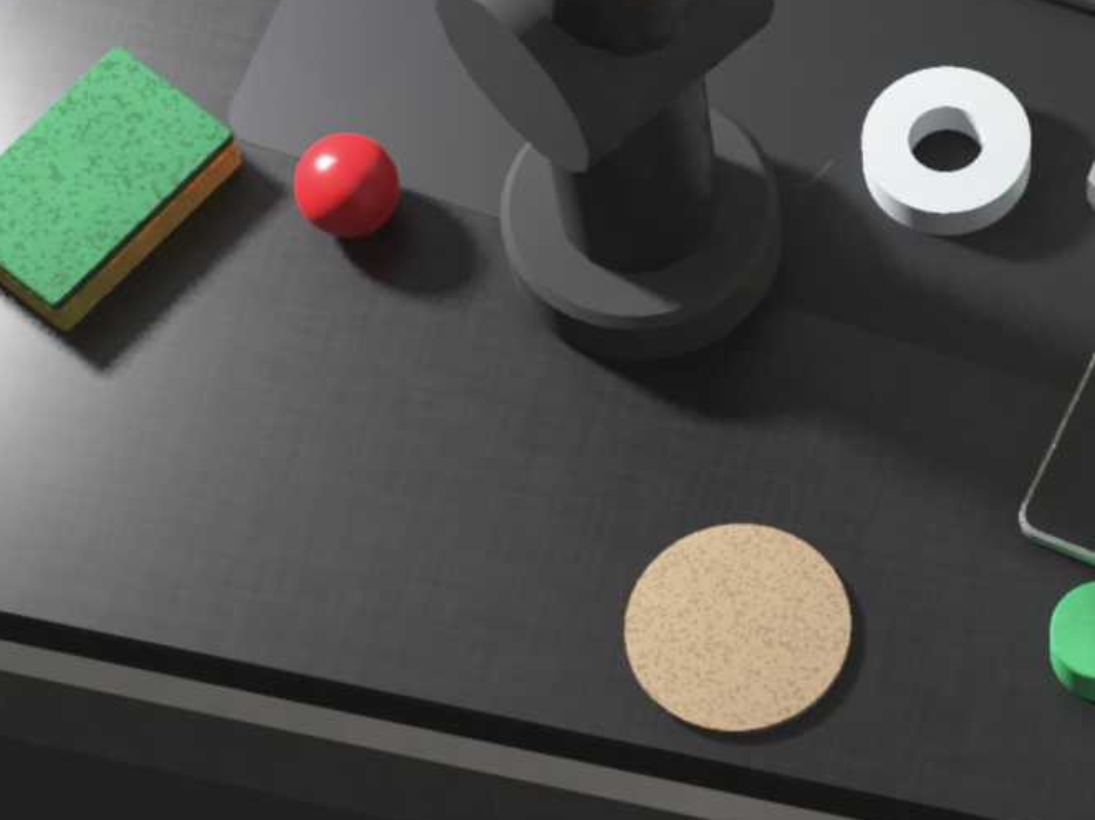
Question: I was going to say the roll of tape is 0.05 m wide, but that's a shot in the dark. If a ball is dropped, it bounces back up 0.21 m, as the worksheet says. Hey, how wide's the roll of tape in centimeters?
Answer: 7 cm

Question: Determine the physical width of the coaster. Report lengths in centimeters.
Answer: 9 cm

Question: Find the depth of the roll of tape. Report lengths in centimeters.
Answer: 181 cm

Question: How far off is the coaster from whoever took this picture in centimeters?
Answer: 174 cm

